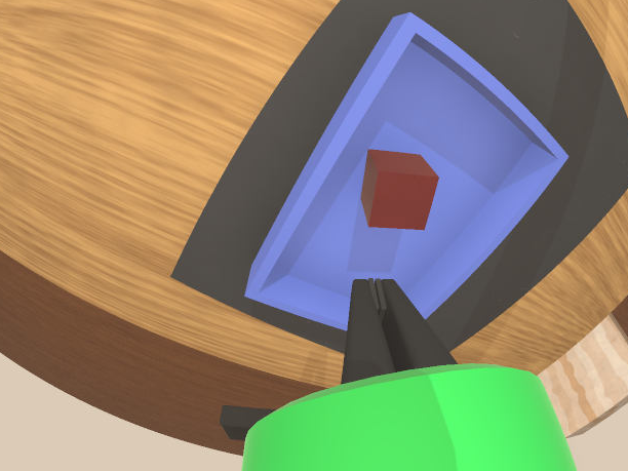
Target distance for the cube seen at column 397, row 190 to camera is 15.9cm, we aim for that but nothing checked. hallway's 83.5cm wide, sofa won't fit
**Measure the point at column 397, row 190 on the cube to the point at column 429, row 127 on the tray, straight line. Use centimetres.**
5.1cm

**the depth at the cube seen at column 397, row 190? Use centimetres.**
16cm

